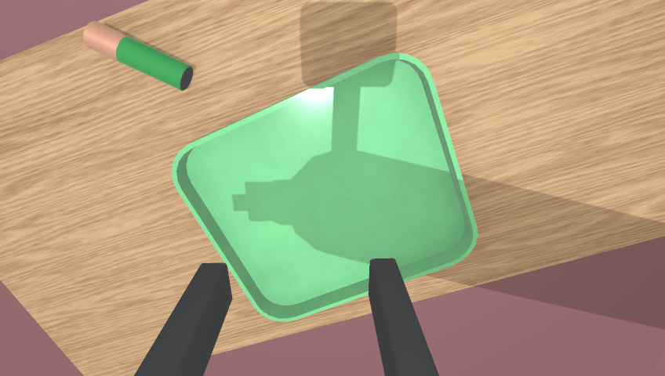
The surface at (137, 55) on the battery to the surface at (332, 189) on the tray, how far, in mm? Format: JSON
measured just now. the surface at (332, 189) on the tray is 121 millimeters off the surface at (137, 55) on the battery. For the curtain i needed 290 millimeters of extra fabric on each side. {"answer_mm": 121}
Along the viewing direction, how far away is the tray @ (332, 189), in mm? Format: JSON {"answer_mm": 188}
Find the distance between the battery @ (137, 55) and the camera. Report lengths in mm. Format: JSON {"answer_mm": 151}
